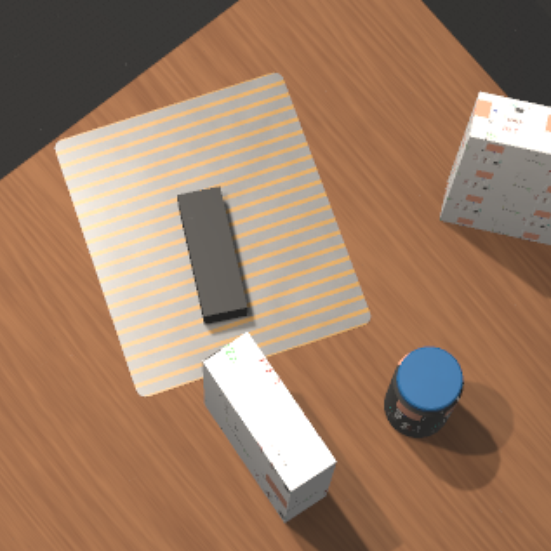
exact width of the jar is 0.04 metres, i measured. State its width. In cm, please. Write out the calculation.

Physical size = 4.0 cm, as given
Answer: 4.0 cm
